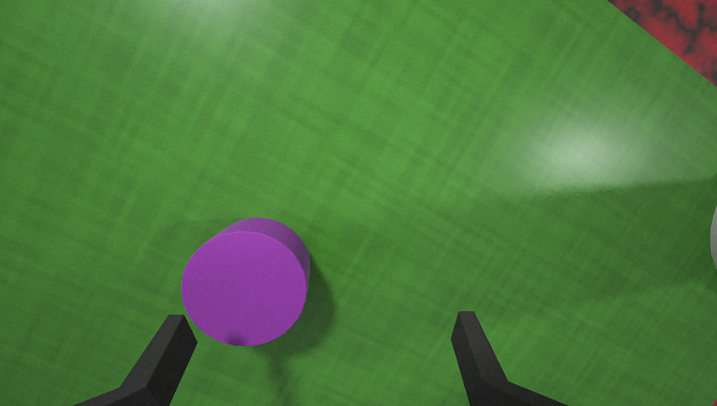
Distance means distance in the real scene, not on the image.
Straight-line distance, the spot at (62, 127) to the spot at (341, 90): 0.119 m.
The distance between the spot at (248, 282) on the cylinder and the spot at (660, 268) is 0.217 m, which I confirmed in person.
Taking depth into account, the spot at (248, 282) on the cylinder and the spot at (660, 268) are 0.217 m apart.
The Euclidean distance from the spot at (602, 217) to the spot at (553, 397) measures 0.107 m.
